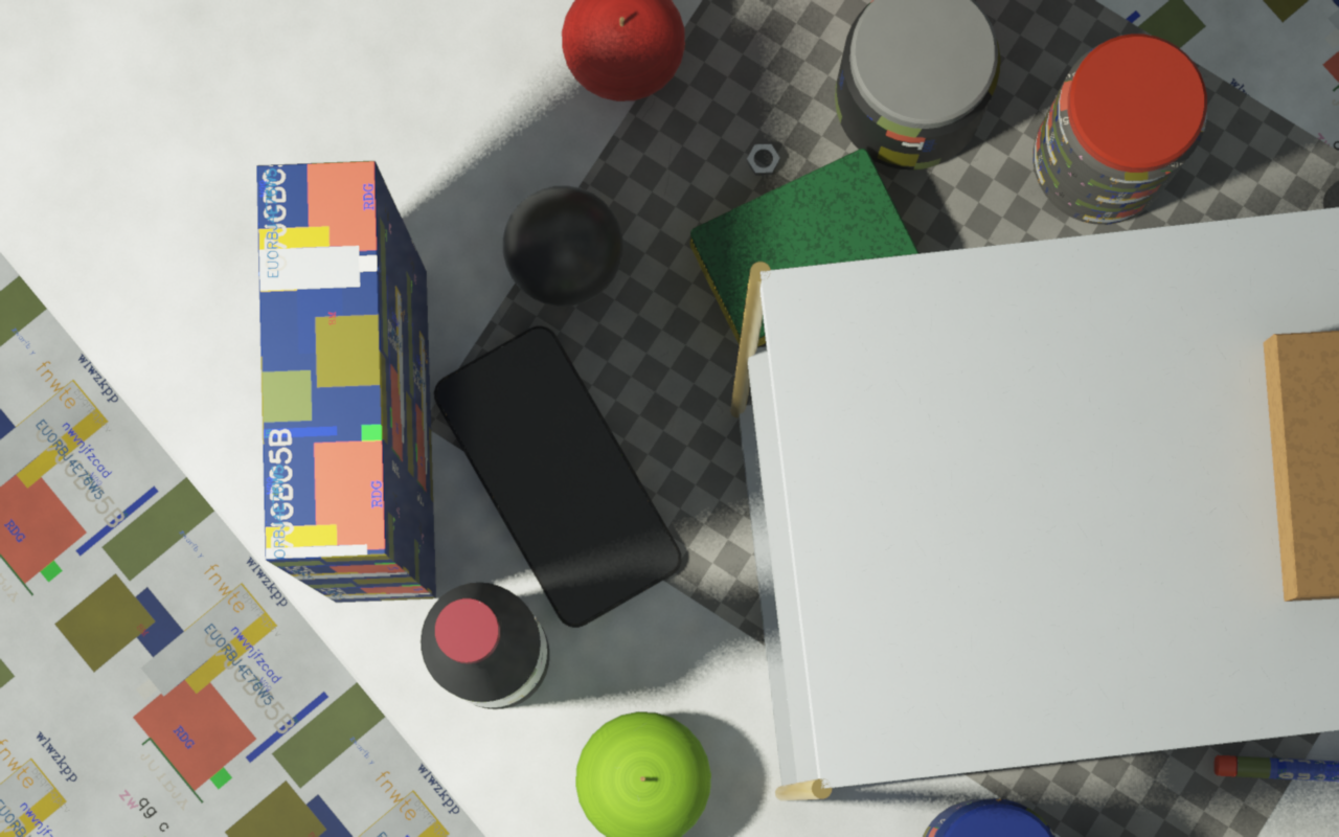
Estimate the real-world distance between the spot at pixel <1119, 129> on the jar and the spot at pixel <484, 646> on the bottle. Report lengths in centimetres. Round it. Just about 43 centimetres.
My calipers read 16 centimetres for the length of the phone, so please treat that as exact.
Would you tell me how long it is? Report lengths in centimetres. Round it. I'll go with the given 16 centimetres.
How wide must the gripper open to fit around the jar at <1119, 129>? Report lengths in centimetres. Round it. 8 centimetres wide.
